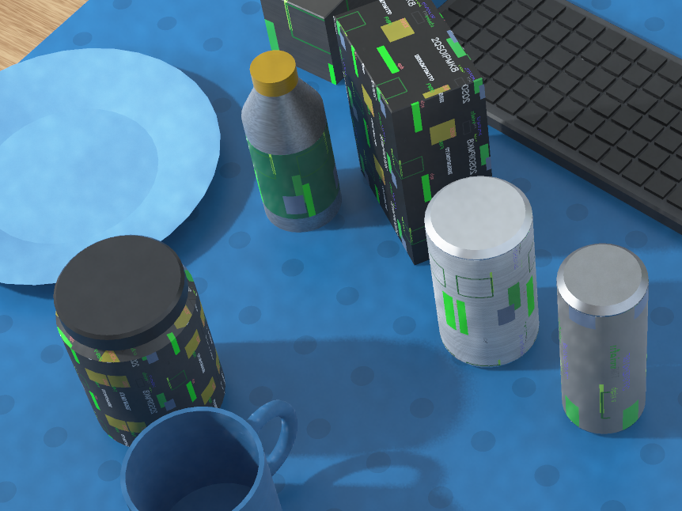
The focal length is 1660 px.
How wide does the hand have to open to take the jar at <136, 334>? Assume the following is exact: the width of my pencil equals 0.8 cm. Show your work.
Depth: about 99.8 cm
Edge pixels: (72, 361), (201, 306)
Size in pixels = sqrt((201 - 72)^2 + (361 - 306)^2) = 140 px
Real size = depth * size in pixels / focal length = 99.8 * 140 / 1660 = 8.4 cm
